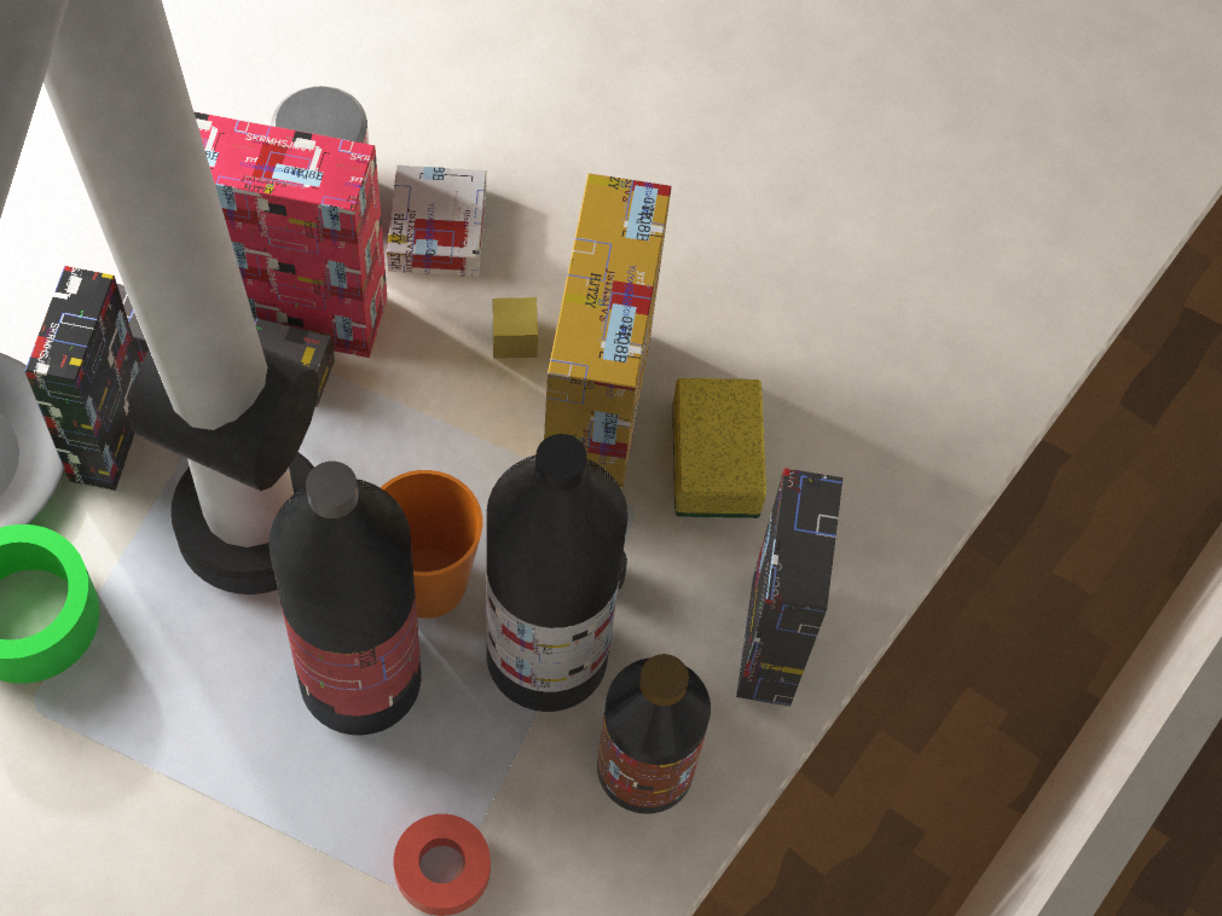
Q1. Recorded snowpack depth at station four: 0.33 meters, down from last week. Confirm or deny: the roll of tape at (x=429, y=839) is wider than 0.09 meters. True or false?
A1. False.

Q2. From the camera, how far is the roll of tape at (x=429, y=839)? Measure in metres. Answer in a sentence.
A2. I'd estimate 1.4 meters.

